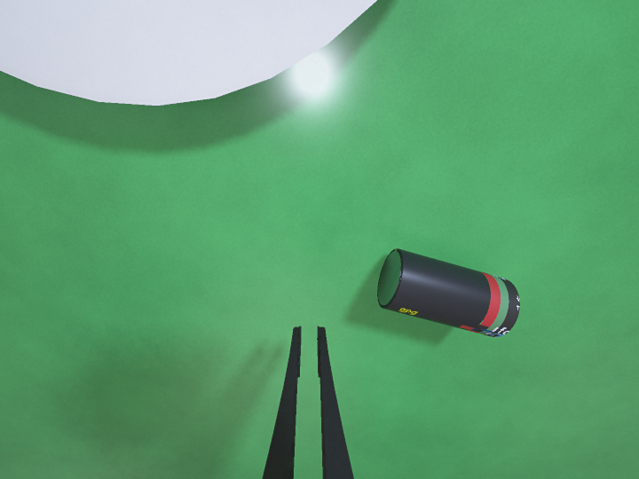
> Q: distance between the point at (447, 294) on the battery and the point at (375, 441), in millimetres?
136 mm
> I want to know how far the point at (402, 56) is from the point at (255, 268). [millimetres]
104 mm
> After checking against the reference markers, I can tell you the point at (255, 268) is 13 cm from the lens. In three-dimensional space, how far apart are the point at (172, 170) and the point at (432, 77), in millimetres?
102 mm
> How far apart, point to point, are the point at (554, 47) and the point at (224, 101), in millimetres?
112 mm
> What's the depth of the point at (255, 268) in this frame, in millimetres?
130 mm
